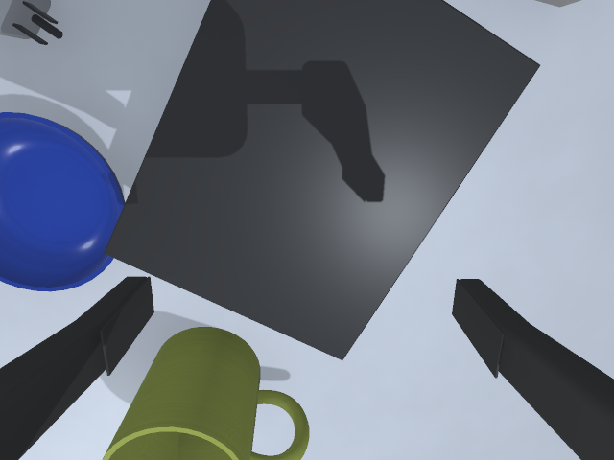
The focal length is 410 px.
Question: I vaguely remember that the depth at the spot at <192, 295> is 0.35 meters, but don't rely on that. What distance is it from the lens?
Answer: 0.297 meters.

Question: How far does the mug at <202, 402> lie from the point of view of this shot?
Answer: It's 0.234 meters away.

